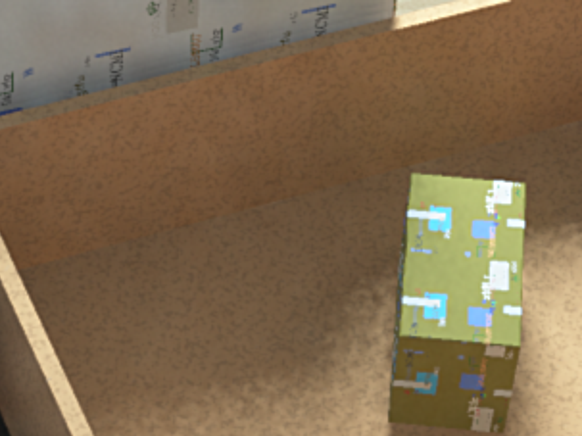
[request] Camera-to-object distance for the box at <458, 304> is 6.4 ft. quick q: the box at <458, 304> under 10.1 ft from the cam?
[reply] Yes
